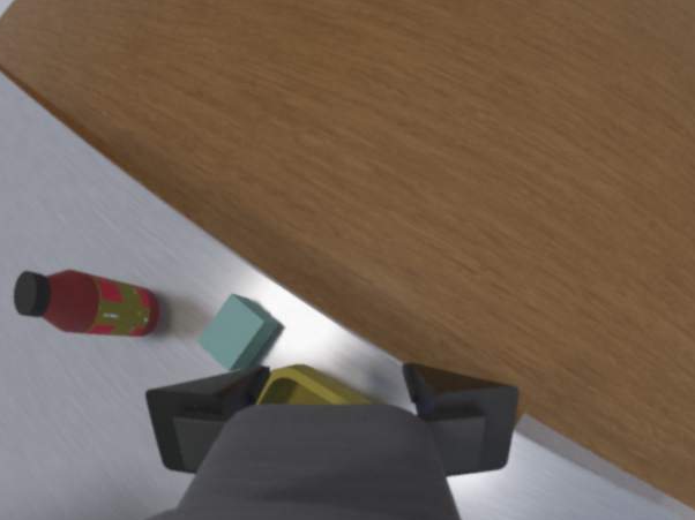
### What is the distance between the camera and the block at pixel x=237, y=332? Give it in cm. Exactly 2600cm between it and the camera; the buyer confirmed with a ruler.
That 2600cm doesn't fit this picture. I'd estimate 26.6cm.

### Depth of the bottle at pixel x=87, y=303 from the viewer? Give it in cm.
22.4cm

